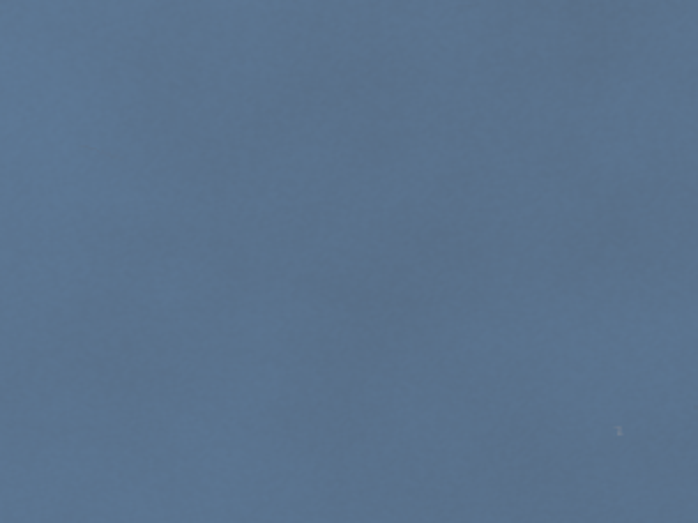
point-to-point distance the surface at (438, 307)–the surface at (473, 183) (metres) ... 0.017
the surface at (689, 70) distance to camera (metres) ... 0.482
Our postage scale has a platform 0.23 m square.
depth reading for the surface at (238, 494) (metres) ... 0.513
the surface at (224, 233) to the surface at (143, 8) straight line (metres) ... 0.031
